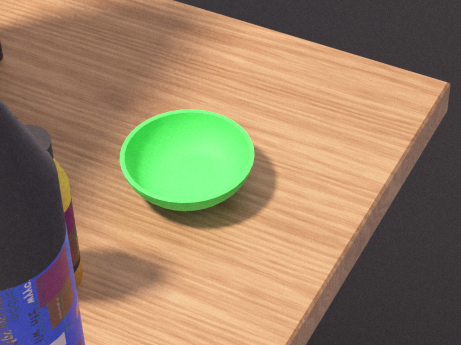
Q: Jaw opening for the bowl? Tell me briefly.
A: Around 87 mm, I'd say.
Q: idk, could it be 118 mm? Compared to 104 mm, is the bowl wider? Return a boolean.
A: False
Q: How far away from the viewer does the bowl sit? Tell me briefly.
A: Roughly 921 mm from the viewpoint.
